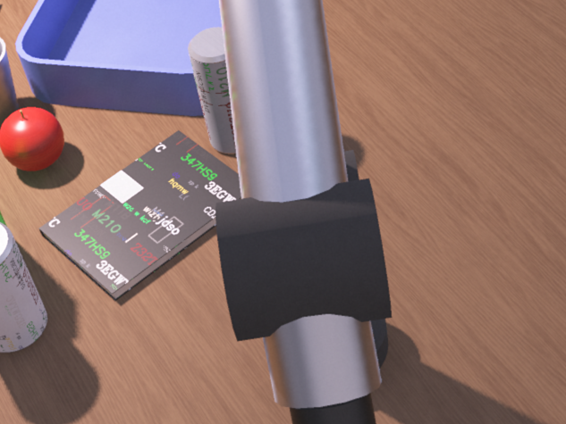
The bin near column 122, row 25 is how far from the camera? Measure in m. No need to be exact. 1.5
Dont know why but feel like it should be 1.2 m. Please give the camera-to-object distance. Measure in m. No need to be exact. 1.5
